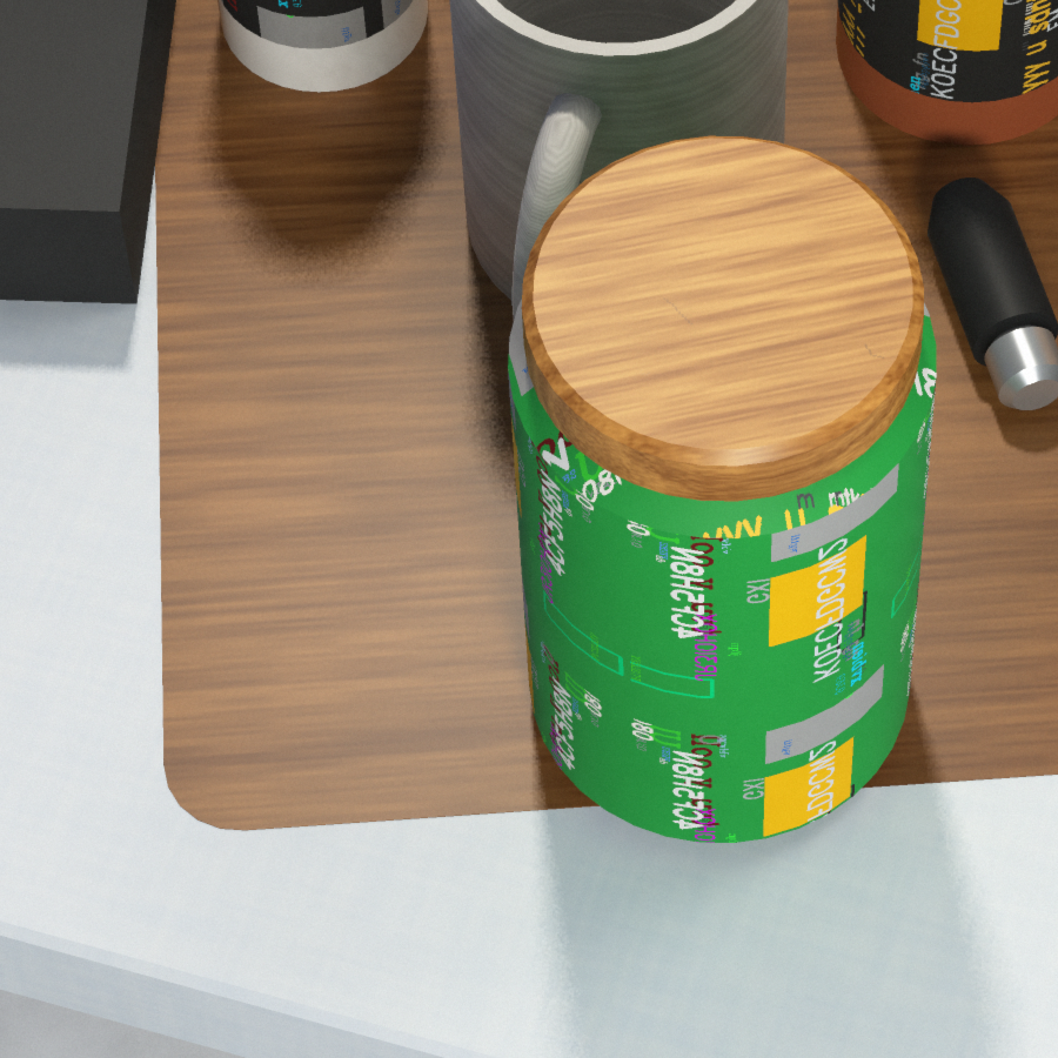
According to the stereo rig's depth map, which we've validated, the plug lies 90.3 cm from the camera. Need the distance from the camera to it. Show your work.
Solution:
Depth = 90.3 cm (from the question)
No estimate is needed, so the answer is 90.3 cm.
